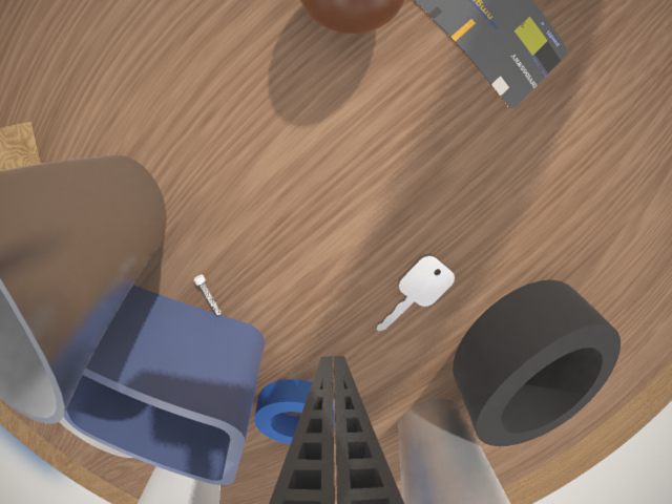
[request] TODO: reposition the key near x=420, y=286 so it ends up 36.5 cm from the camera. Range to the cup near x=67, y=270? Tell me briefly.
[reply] 6.5 cm, roughly.
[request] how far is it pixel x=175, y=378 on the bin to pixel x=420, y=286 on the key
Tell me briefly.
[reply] 12.8 cm or so.
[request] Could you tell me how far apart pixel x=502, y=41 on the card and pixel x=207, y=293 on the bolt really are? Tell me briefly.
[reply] I get 19.4 cm.
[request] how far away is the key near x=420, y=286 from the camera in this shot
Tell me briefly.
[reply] It's roughly 16.1 cm from the lens.
